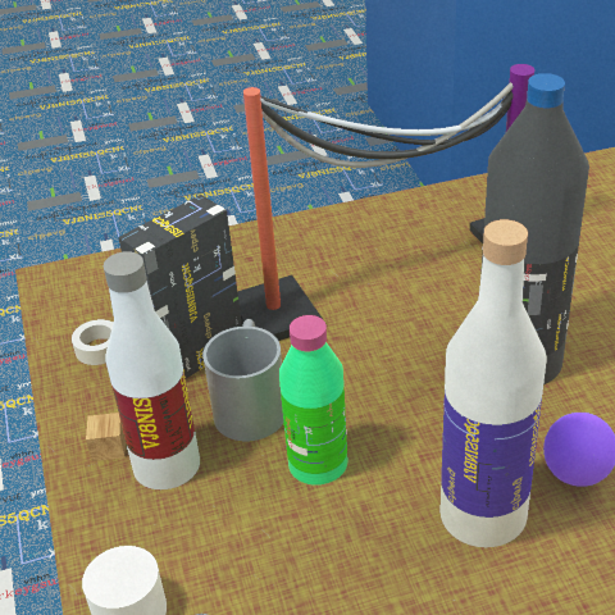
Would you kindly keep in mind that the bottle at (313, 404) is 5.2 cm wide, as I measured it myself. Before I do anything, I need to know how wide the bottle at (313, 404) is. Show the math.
Physical size = 5.2 cm (your figure)
So the width is 5.2 cm.
